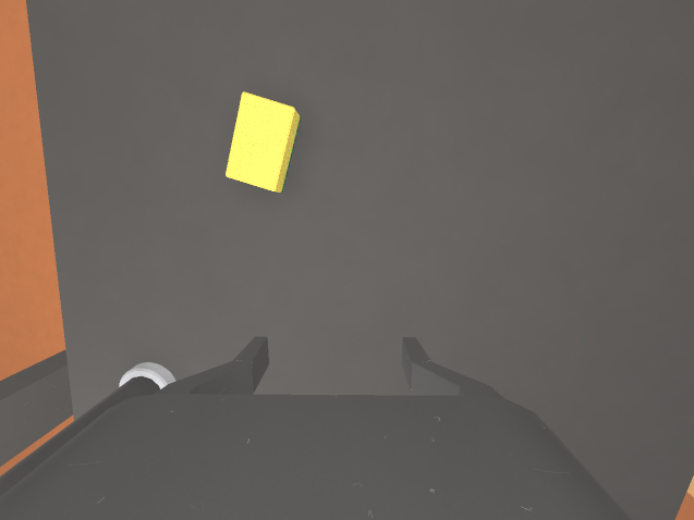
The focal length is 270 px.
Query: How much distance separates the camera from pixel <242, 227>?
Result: about 41.2 cm
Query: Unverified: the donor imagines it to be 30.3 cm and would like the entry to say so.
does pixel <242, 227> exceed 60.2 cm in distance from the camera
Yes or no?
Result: no
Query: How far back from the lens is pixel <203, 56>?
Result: about 37 cm
